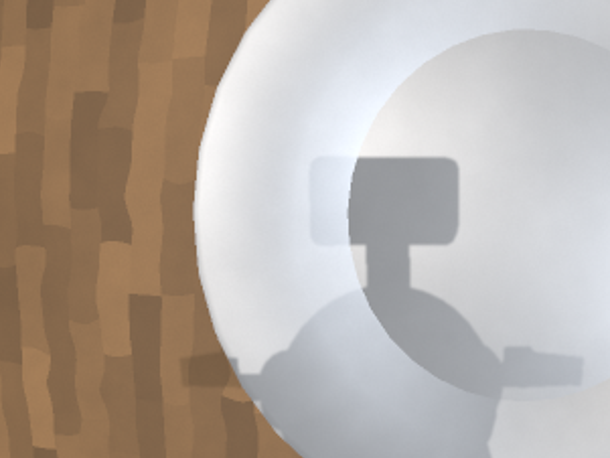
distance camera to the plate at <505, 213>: 21.6 centimeters.
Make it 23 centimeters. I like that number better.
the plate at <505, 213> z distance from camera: 21.6 centimeters.
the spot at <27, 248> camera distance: 23.8 centimeters.
